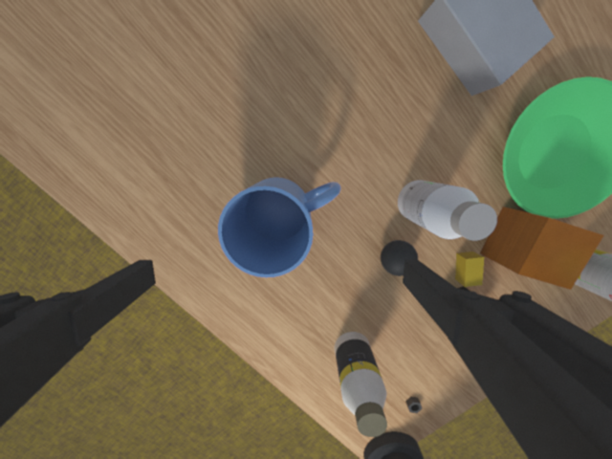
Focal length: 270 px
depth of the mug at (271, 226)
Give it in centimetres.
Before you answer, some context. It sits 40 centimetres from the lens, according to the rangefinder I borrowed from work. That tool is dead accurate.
40 centimetres
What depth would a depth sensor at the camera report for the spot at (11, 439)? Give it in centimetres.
Approx. 153.5 centimetres
